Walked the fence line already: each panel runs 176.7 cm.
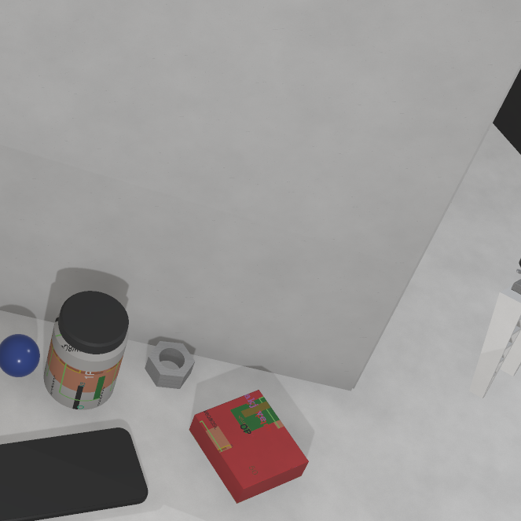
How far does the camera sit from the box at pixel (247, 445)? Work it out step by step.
Physical size ≈ 7.6 cm
Edge pixels: (214, 467), (282, 423)
Apparent size = √((282 − 214)² + (467 − 423)²) = 81 px
Focal length ≈ 1340 px
Distance from the camera = focal length × physical size ÷ apparent size = 1340 × 7.6 ÷ 81 = 125.7 cm
